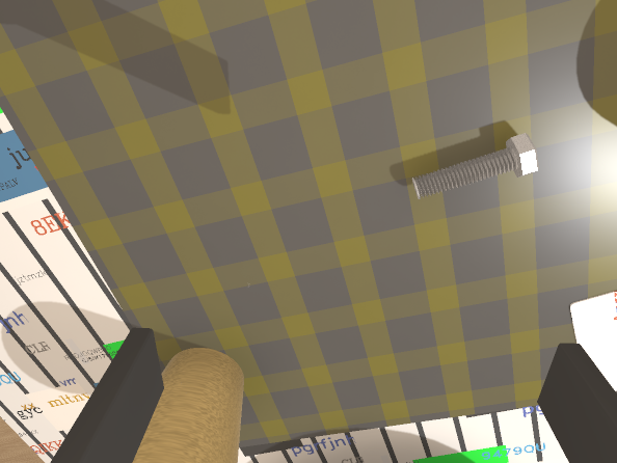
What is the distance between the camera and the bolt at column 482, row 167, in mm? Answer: 204 mm
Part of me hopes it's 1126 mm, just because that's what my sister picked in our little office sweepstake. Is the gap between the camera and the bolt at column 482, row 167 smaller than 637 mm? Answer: yes
